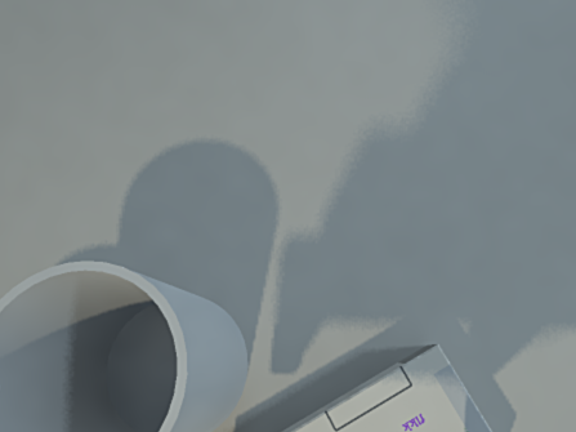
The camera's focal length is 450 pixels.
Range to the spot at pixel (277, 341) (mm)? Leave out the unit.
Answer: 212
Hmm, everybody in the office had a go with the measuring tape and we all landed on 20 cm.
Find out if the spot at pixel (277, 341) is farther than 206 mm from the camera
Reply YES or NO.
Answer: NO
